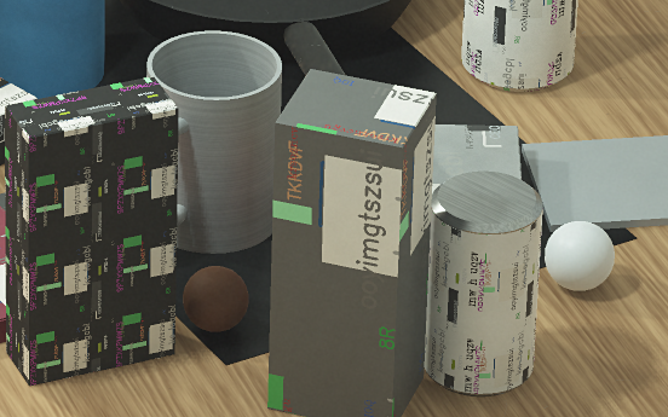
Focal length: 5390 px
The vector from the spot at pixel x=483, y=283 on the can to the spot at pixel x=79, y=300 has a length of 0.24 m.
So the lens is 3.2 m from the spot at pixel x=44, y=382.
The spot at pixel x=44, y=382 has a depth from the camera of 3.2 m.
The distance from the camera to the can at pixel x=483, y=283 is 3.15 m.
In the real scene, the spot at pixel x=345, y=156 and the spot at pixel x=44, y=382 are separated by 0.26 m, point to point.
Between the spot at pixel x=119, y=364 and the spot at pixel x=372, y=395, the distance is 0.16 m.
